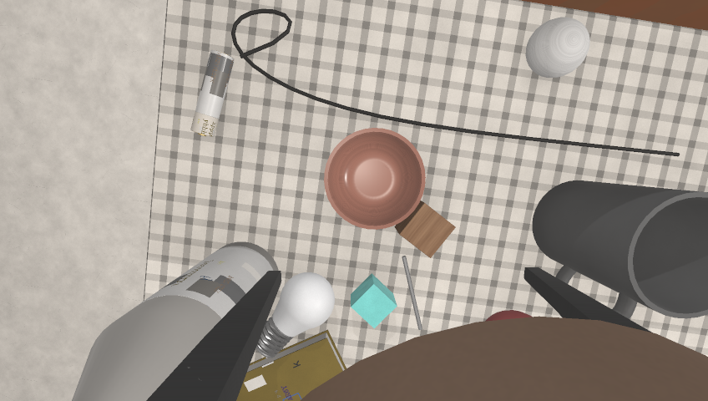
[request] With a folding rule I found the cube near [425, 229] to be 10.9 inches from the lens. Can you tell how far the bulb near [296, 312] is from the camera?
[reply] 10.6 inches
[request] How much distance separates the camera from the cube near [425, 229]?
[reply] 10.9 inches
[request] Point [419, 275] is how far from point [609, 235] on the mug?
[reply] 5.7 inches
